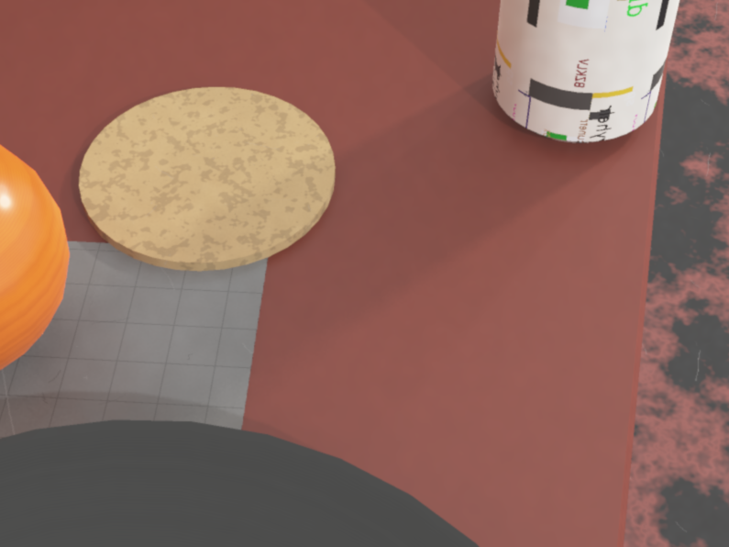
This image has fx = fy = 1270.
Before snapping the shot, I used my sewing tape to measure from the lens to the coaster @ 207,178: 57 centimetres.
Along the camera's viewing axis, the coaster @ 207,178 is 57 centimetres out.
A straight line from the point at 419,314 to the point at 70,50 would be 24 centimetres long.
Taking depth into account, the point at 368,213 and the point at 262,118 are 8 centimetres apart.
